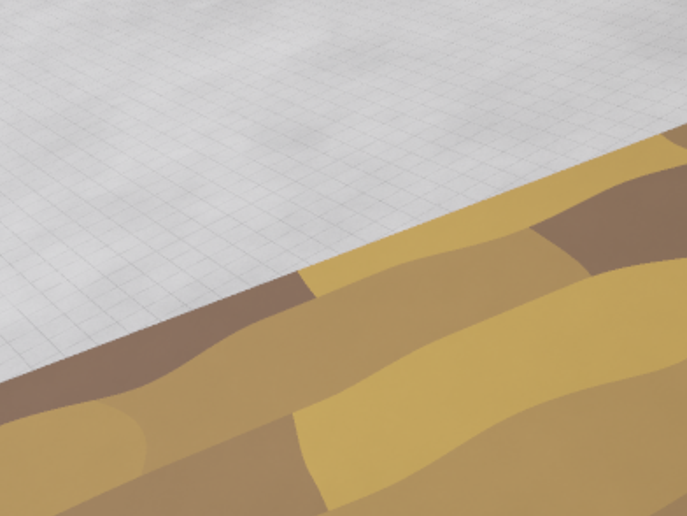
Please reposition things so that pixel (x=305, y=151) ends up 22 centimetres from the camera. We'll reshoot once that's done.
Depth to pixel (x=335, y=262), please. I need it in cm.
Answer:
31
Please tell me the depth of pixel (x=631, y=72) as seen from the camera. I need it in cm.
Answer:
38.1
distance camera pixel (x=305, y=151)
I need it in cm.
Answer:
37.8
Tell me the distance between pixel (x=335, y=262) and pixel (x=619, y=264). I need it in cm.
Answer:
7.8
